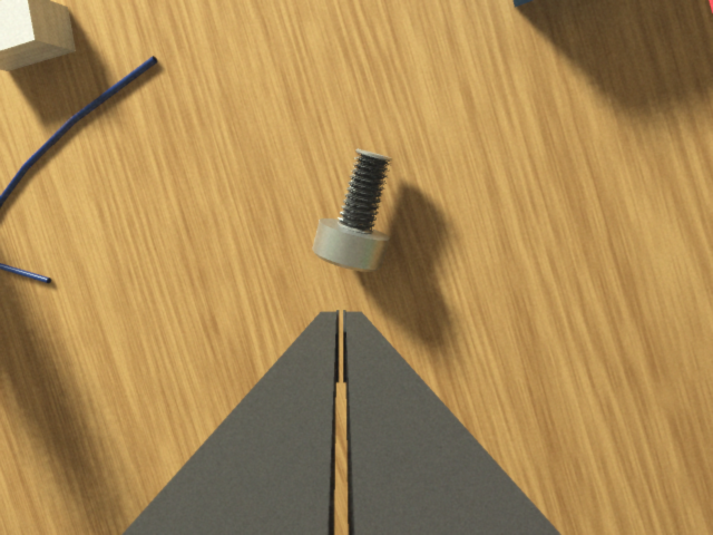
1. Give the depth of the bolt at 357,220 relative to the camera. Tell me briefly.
Along the camera's viewing axis, the bolt at 357,220 is 28.1 centimetres out.
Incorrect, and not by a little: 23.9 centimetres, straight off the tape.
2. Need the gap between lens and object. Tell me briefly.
The z-distance from the camera to the bolt at 357,220 is 23.9 centimetres.
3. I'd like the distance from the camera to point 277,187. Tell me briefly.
The z-distance from the camera to point 277,187 is 27.4 centimetres.
